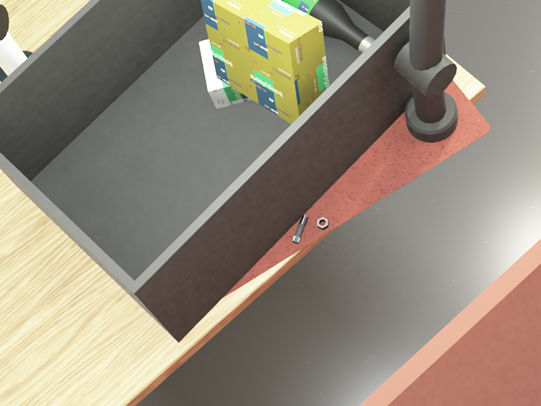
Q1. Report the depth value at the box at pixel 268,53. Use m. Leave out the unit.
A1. 1.55

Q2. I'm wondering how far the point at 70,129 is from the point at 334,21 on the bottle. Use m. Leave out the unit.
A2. 0.46

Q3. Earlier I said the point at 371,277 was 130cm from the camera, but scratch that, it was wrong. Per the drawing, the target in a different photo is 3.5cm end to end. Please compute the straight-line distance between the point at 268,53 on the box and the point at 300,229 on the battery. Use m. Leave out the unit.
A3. 0.28

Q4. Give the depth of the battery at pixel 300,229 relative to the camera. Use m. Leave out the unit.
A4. 1.66

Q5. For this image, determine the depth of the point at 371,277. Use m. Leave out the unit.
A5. 2.58

